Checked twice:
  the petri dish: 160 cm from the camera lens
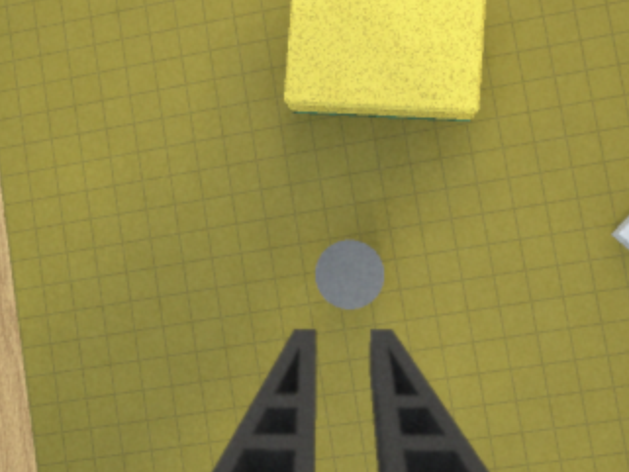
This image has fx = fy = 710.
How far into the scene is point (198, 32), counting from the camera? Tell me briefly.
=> The camera is 44 cm from point (198, 32).
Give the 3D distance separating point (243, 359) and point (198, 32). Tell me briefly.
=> It's about 20.4 cm.
